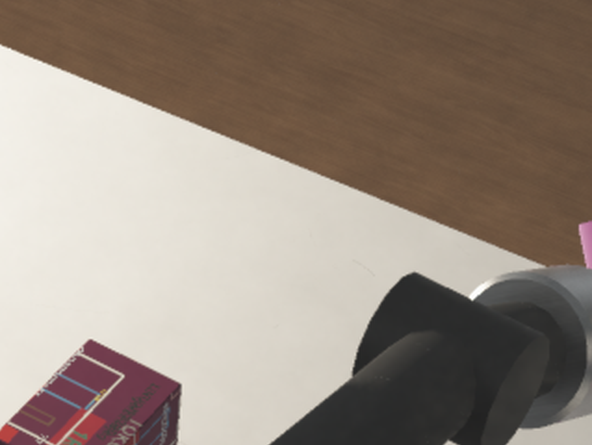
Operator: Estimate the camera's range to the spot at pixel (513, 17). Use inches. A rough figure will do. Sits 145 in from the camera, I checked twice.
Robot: 145
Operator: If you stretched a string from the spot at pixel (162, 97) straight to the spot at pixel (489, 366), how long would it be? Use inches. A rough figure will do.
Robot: 93
